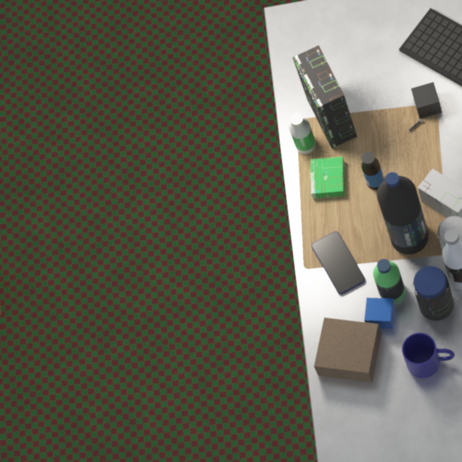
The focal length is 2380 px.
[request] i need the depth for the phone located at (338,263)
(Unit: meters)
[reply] 5.4
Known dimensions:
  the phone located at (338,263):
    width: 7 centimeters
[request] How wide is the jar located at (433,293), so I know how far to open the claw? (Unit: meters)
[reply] 0.08
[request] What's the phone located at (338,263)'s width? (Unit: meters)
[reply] 0.07
